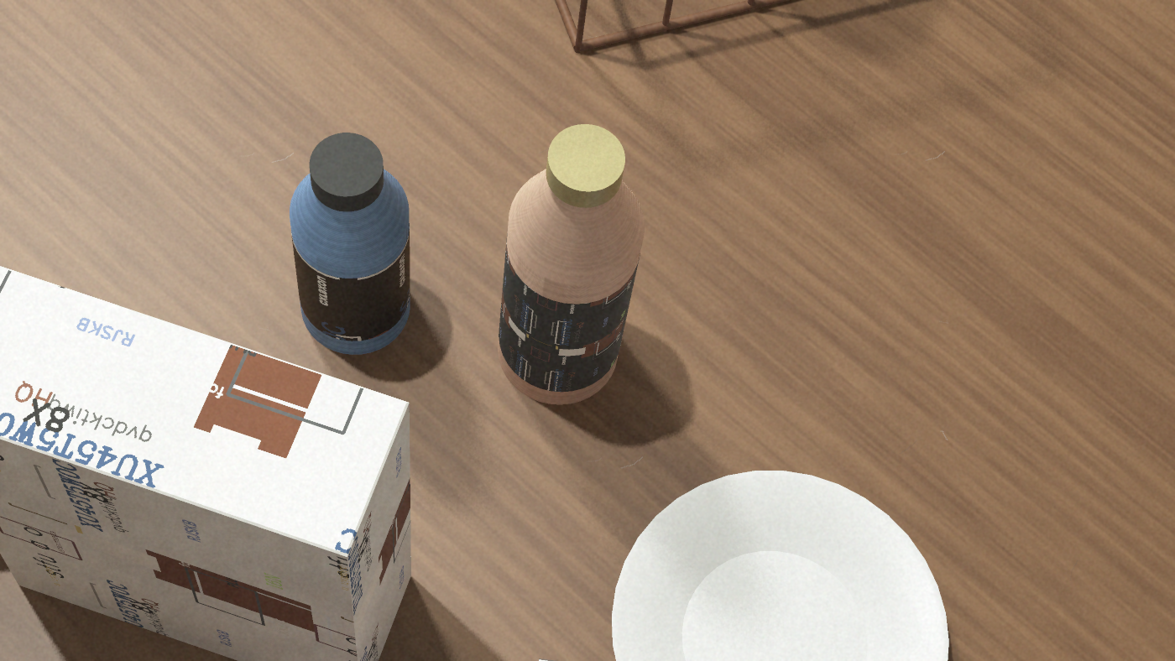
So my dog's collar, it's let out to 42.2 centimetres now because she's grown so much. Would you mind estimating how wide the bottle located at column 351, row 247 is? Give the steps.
Depth: about 85.7 cm
Opposite edges: (293, 244), (409, 242)
Apparent span = sqrt((409 - 293)^2 + (244 - 242)^2) = 116 px
Focal length: about 2020 px
Actual span = depth * apparent span / focal length = 85.7 * 116 / 2020 = 4.9 cm
